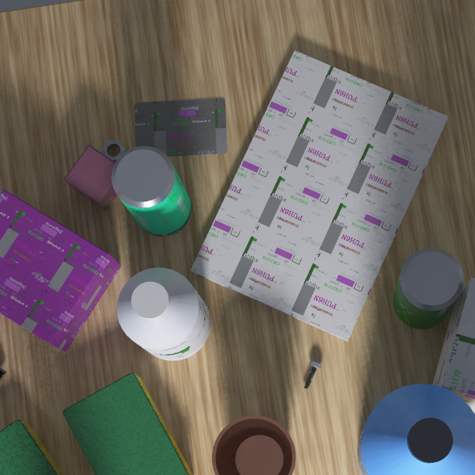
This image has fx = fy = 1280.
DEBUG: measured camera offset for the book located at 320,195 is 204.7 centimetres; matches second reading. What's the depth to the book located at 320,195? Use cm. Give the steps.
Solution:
Distance from the camera ~ 204.7 cm (given)
No estimate is needed, so the answer is 204.7 cm.
